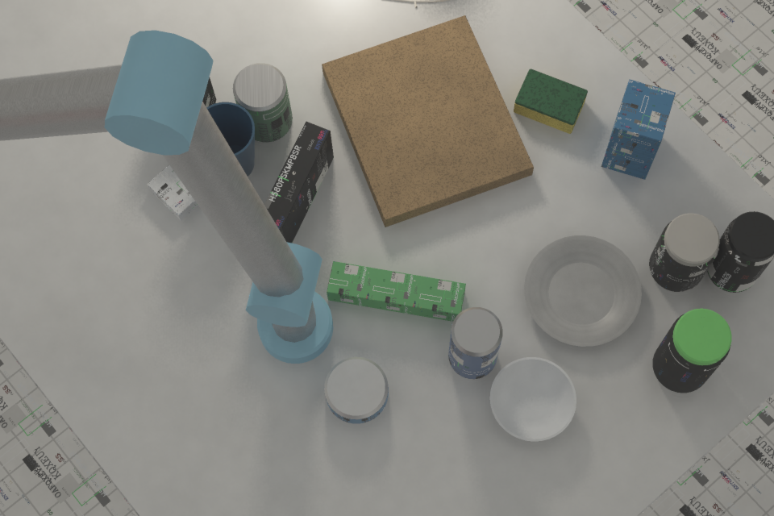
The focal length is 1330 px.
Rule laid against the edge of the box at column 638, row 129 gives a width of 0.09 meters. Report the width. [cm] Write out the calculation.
True span = 9.0 cm (as stated)
Answer: 9.0 cm
